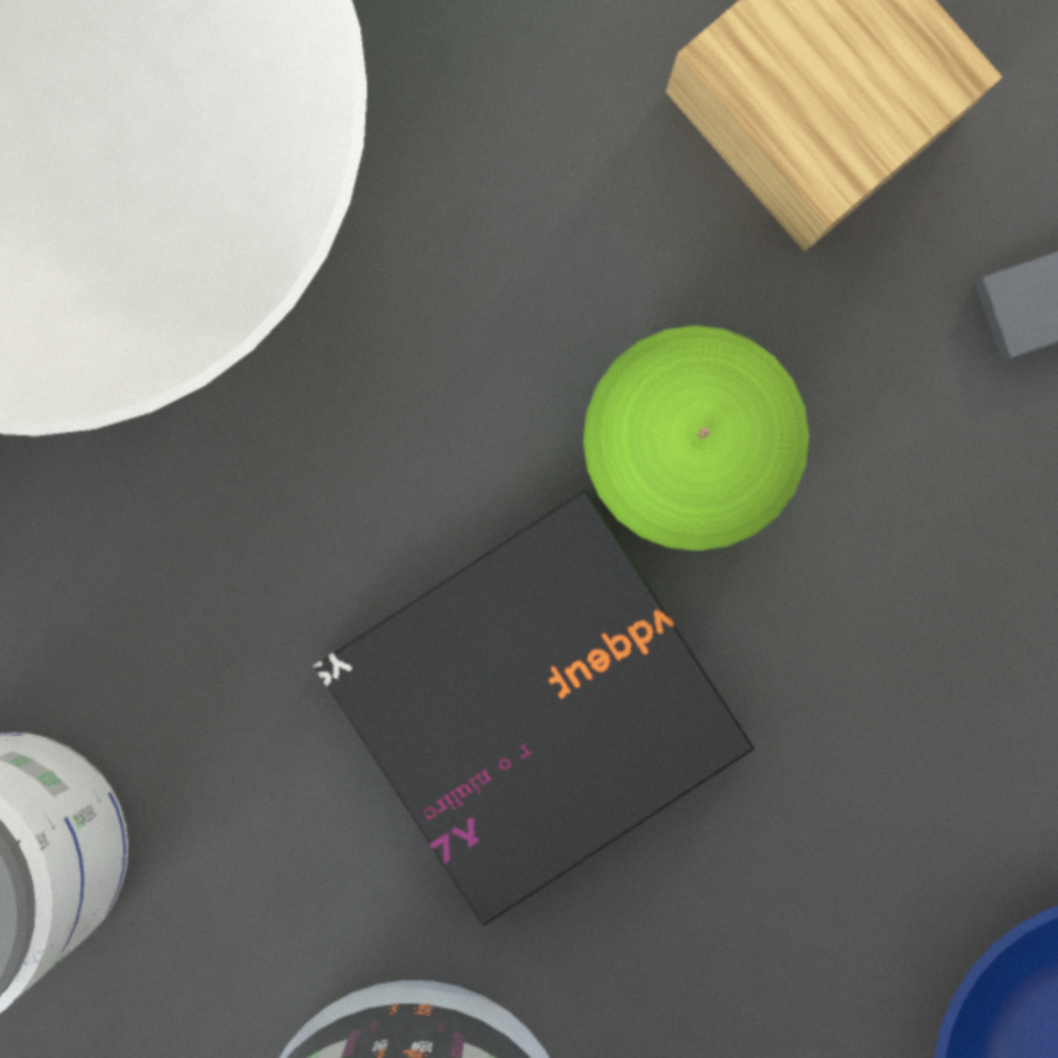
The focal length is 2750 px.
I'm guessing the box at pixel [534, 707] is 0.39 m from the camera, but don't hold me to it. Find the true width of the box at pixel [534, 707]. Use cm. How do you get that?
Depth ≈ 74.7 cm
Edge pixels: (399, 795), (670, 618)
Apparent span = sqrt((670 - 399)^2 + (795 - 618)^2) = 324 px
Actual span = depth * apparent span / focal length = 74.7 * 324 / 2750 = 8.8 cm
